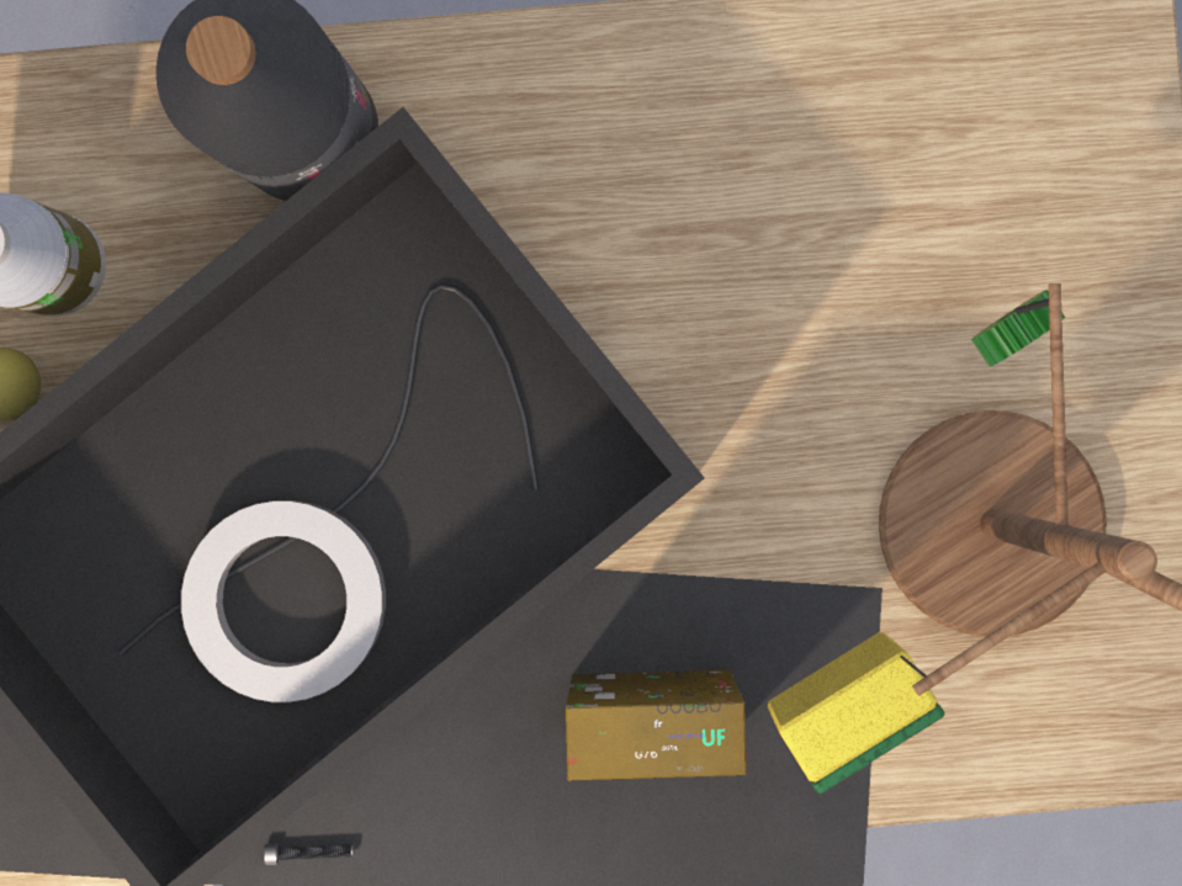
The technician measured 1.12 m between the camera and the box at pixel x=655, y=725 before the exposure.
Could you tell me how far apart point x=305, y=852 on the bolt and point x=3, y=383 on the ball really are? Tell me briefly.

Straight line: 0.29 m.

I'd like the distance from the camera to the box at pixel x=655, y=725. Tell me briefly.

It's 1.12 m away.

